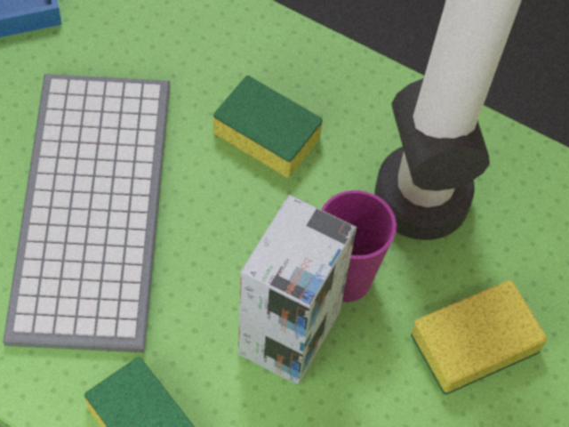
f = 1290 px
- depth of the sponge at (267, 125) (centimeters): 128.4
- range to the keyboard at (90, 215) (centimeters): 125
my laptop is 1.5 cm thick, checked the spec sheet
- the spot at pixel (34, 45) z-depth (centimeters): 136.3
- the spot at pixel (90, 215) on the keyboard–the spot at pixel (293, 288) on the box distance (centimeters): 28.9
